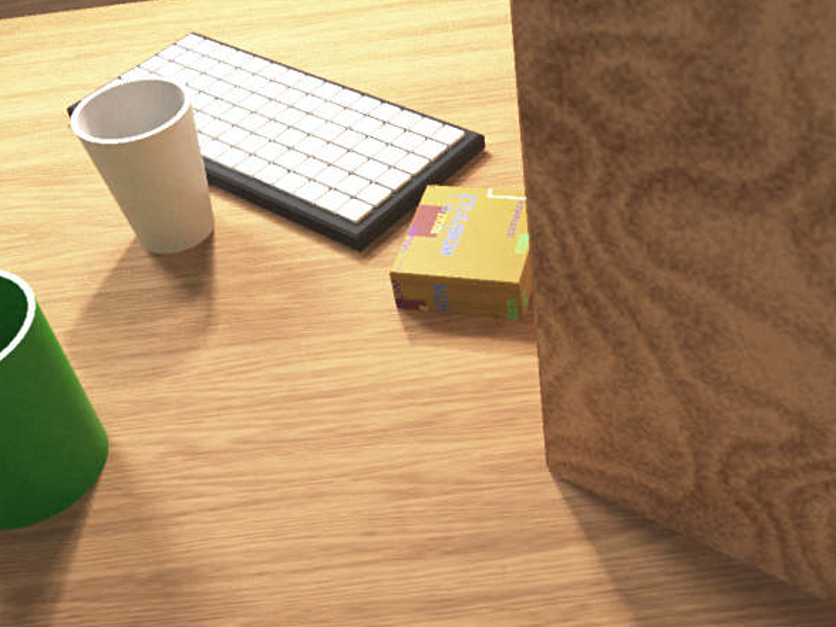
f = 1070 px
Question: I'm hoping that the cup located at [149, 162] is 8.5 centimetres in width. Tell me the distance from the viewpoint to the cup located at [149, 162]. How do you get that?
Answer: Actual size ≈ 6.2 cm
Opposite edges: (110, 189), (198, 137)
Size in the image = √((198 - 110)² + (189 - 137)²) = 102 px
Distance = focal length × actual size / size in the image = 1070 × 6.2 / 102 = 65.0 cm
